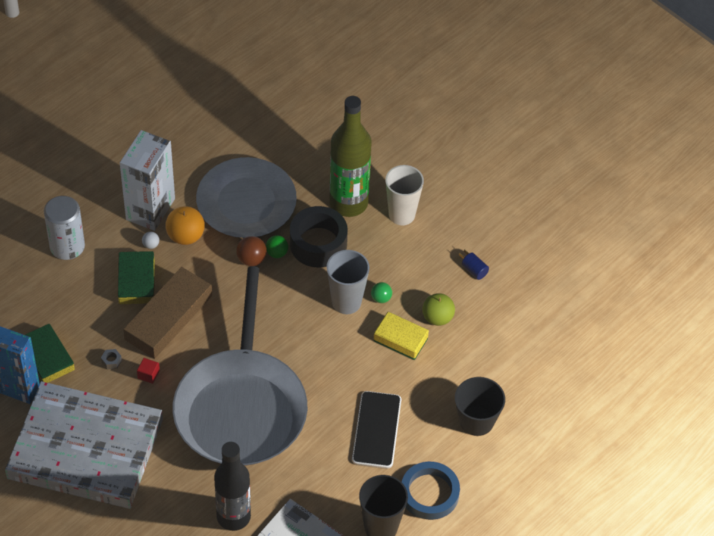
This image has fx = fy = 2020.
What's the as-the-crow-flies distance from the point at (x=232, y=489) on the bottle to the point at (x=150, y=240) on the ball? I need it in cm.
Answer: 63 cm
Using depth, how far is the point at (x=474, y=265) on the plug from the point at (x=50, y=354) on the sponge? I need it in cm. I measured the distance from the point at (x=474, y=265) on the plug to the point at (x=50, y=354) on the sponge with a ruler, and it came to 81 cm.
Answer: 81 cm
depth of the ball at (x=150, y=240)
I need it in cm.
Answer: 384 cm
